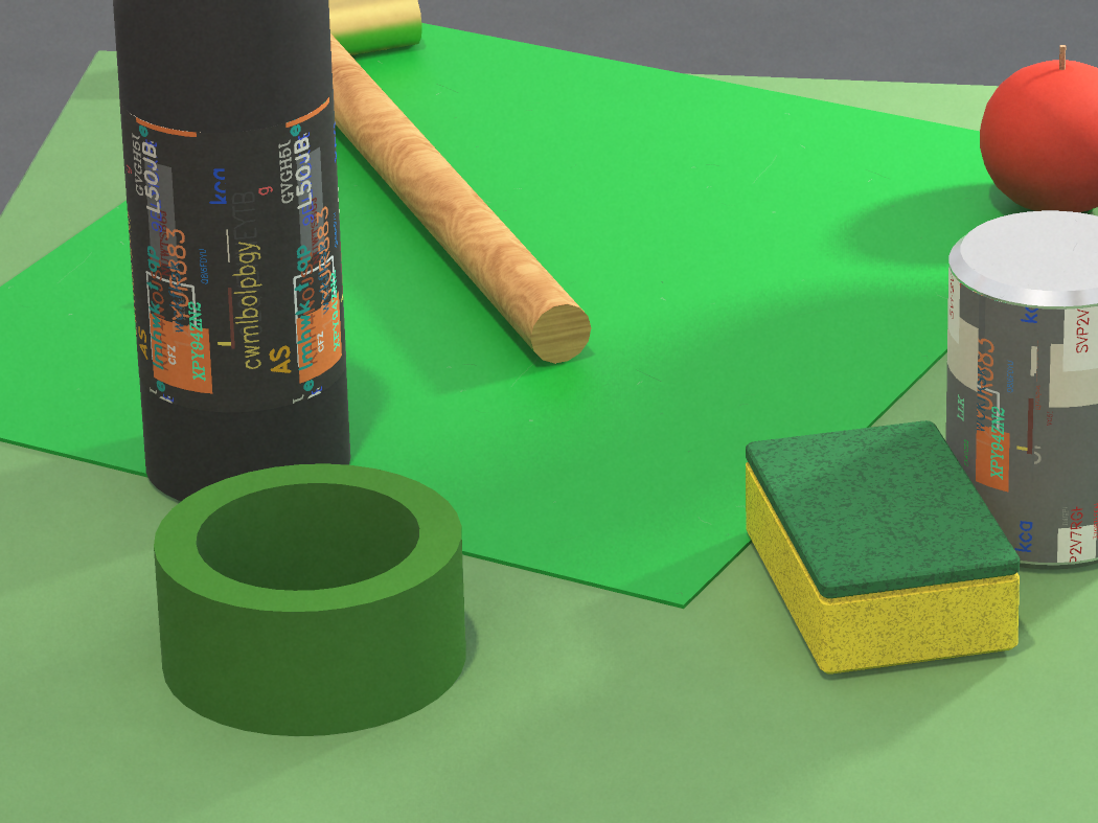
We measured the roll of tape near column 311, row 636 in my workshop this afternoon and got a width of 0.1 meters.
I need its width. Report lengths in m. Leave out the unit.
0.1
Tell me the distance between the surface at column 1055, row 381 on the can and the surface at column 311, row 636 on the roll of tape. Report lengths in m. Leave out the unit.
0.27
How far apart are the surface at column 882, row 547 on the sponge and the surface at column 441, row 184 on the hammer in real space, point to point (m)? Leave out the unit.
0.36
